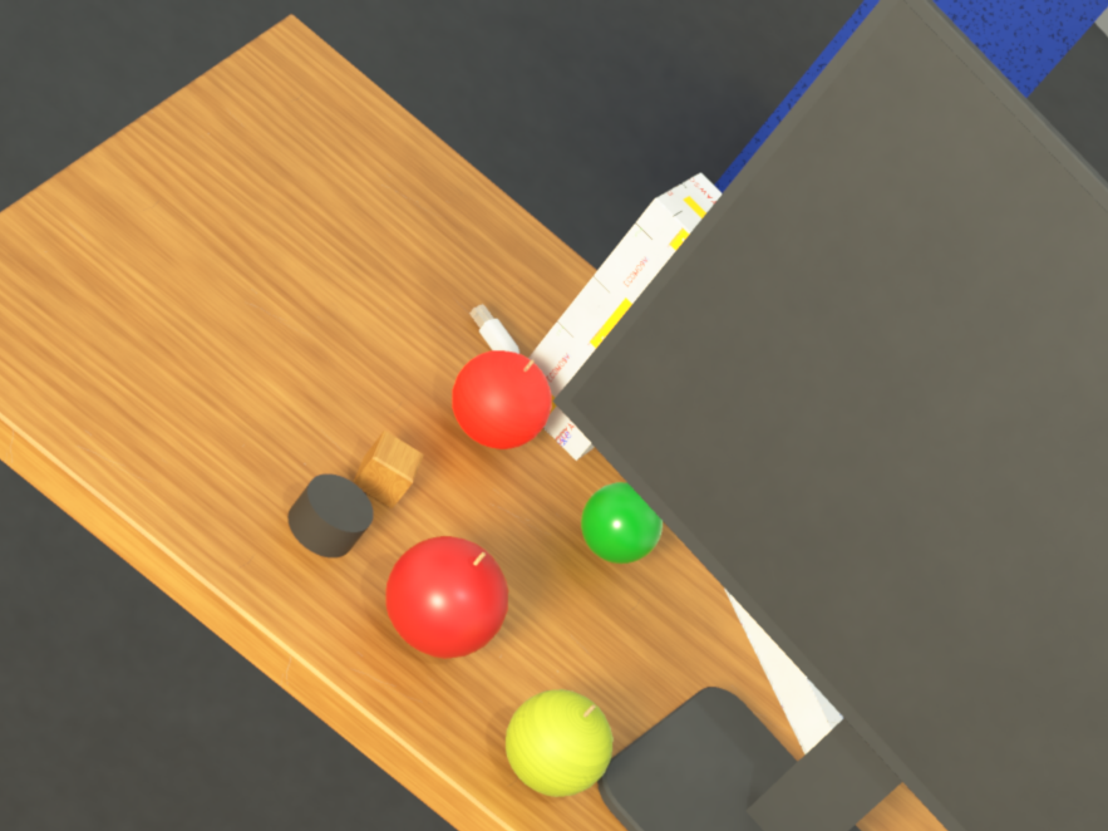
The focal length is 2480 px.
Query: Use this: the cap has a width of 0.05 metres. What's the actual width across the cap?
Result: 0.05 metres
